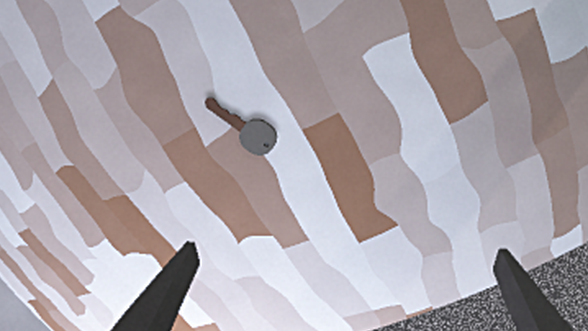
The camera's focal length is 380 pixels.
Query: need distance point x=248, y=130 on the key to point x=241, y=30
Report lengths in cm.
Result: 6.7 cm.
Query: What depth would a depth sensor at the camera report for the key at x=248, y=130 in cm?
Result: 25.6 cm.
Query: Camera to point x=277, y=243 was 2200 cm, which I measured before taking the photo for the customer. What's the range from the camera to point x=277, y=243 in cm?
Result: That 2200 cm doesn't fit this picture. I'd estimate 30.4 cm.
